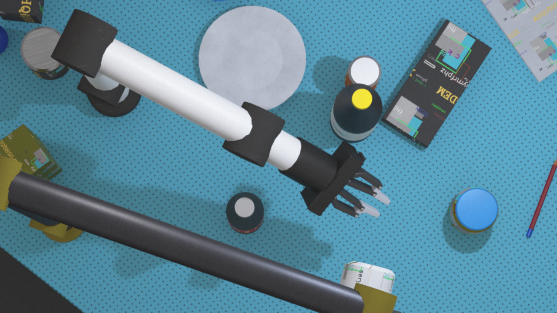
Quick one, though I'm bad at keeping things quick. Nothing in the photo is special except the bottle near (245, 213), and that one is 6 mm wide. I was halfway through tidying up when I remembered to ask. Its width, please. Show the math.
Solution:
6 mm can't be right, so I'll go by the picture.
Depth ≈ 306.2 cm
Endpoints: (226, 213), (263, 213)
Size in pixels = 263 - 226 = 37 px
Focal length ≈ 1950 px
Actual size = depth · size in pixels / focal length = 306.2 · 37 / 1950 = 5.8 cm
